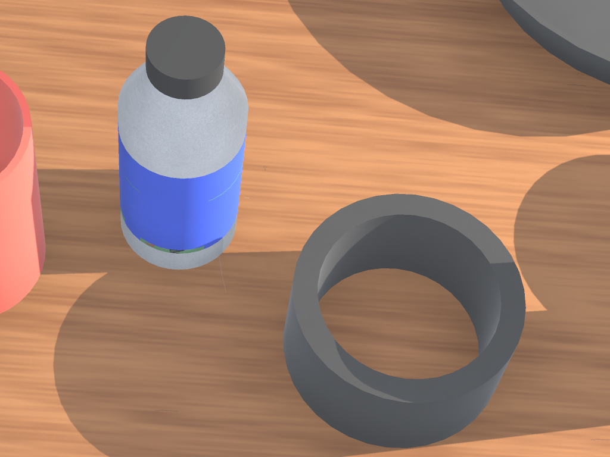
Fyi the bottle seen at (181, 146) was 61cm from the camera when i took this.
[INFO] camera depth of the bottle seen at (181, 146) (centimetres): 61
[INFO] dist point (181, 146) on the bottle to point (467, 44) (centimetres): 22
